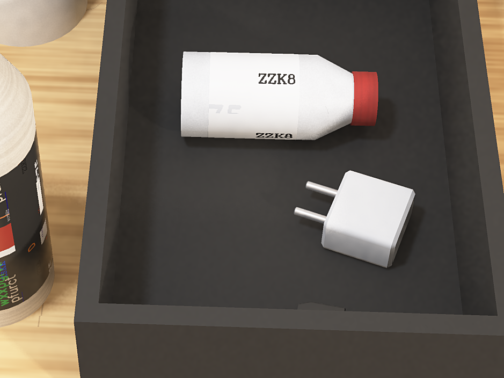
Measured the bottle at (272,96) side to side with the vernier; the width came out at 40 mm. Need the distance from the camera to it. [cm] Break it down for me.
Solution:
True size = 4.0 cm, as given
Endpoints: (278, 138), (280, 53)
Size in the image = √((280 − 278)² + (138 − 53)²) = 85 px
Focal length ≈ 1370 px
Depth = focal length × true size ÷ size in the image = 1370 × 4.0 ÷ 85 = 64.5 cm
